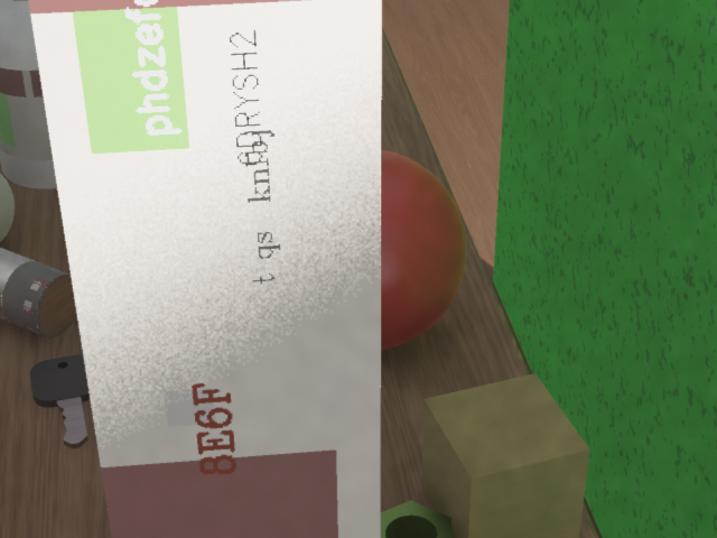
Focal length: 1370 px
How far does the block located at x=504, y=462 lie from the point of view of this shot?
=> The block located at x=504, y=462 has a depth from the camera of 16.4 inches.
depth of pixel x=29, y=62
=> The depth of pixel x=29, y=62 is 23.3 inches.
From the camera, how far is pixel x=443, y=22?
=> The z-distance from the camera to pixel x=443, y=22 is 92.1 inches.
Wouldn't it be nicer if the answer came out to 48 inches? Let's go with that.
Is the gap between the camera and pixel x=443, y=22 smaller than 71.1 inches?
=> no
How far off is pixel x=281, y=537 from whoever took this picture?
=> The depth of pixel x=281, y=537 is 10.3 inches.
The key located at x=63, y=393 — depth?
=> The camera sees the key located at x=63, y=393 at a depth of 19.8 inches.
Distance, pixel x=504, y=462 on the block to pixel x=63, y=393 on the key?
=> In the real scene, pixel x=504, y=462 on the block and pixel x=63, y=393 on the key are separated by 6.9 inches, point to point.
